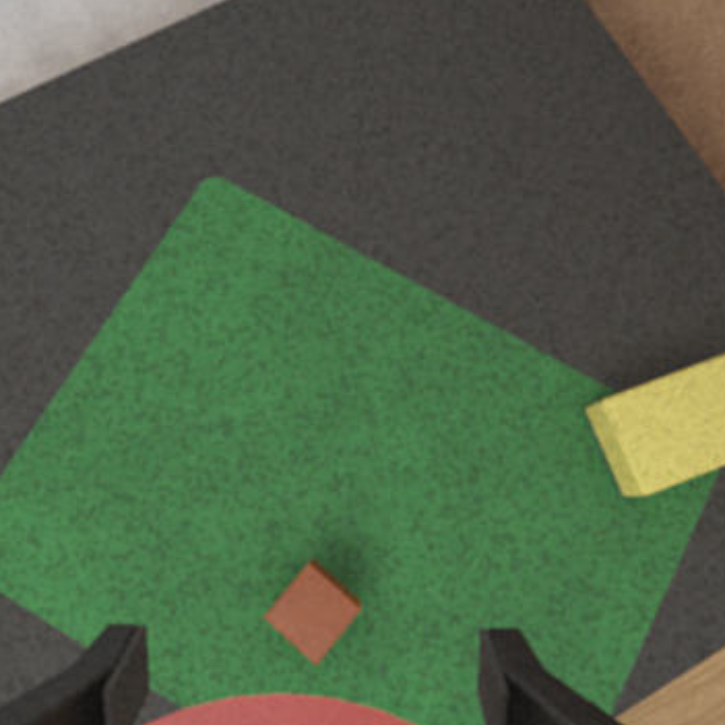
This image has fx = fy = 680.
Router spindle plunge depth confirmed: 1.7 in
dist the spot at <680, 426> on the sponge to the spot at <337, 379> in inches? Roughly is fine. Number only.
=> 9
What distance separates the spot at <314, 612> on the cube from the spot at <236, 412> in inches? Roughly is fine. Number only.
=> 6
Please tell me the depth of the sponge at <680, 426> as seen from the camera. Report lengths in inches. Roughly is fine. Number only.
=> 18
